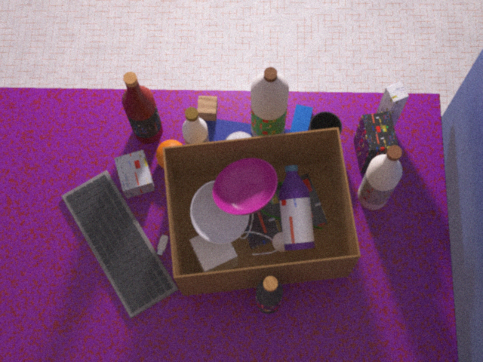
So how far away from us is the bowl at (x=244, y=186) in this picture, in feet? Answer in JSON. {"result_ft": 5.5}
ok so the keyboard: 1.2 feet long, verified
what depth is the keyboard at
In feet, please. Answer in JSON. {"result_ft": 6}
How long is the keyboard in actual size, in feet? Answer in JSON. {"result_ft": 1.2}
